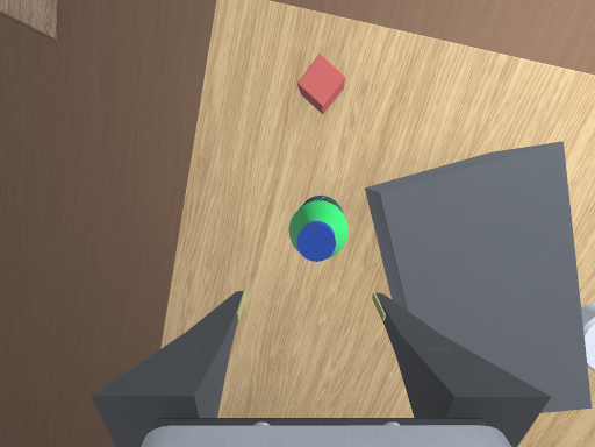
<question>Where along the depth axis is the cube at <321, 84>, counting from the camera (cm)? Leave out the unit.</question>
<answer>23.9</answer>
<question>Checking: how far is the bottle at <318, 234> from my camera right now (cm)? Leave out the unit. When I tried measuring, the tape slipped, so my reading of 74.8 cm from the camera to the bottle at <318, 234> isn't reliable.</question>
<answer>17.6</answer>
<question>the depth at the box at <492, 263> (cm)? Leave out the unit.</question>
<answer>20.4</answer>
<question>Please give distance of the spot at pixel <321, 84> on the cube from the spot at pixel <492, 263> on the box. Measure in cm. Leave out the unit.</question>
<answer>23.4</answer>
